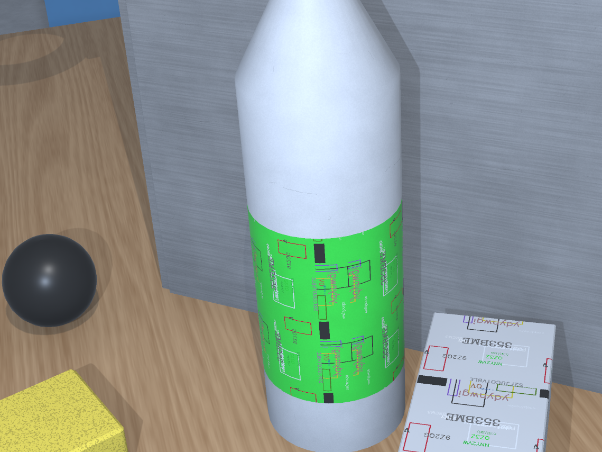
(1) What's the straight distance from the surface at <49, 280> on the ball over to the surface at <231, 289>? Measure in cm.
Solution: My estimate is 12.9 cm.
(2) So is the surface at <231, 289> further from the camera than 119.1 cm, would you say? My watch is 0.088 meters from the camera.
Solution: nope
